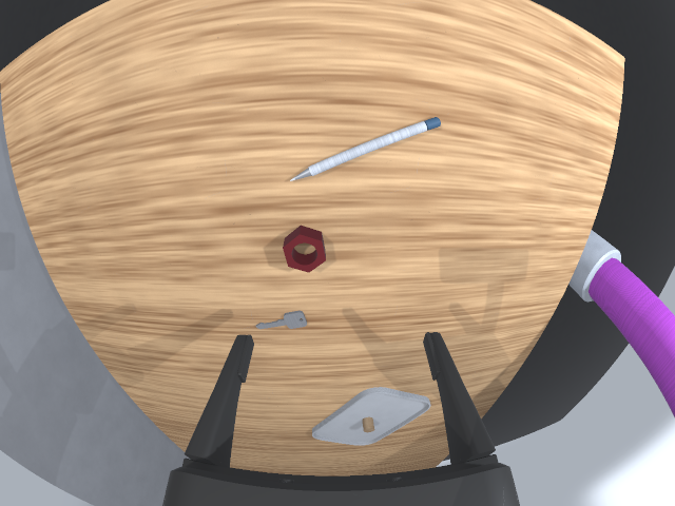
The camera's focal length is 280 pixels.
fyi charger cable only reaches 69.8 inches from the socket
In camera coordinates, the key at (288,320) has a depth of 11.2 inches.
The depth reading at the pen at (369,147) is 7.7 inches.
